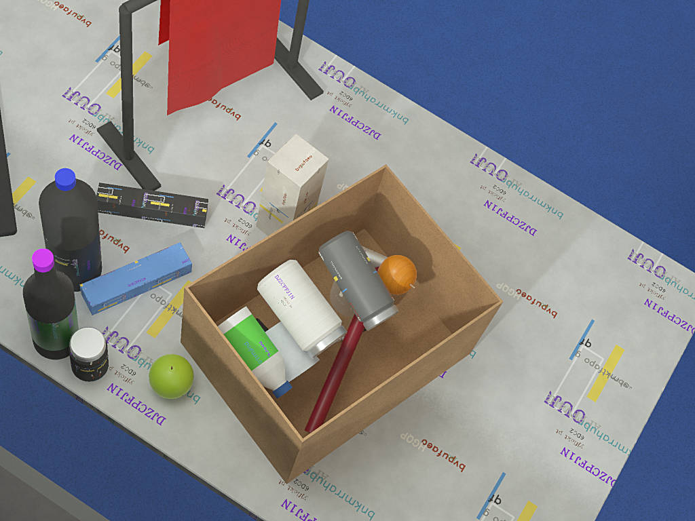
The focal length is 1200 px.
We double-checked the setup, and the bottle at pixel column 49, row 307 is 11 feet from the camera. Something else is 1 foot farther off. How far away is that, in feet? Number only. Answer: 12
